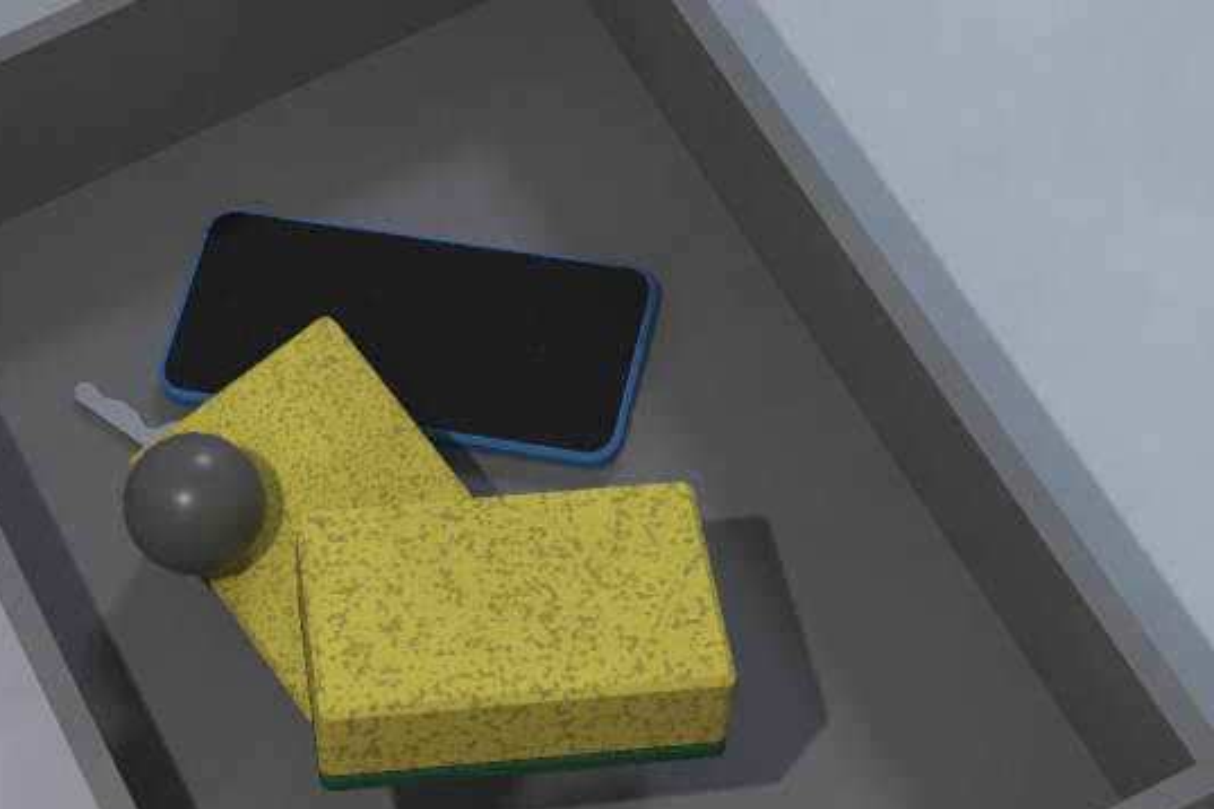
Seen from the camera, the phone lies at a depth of 0.939 m.
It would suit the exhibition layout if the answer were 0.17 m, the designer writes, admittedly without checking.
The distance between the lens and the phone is 0.939 m.
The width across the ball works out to 0.039 m.
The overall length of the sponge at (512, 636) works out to 0.108 m.
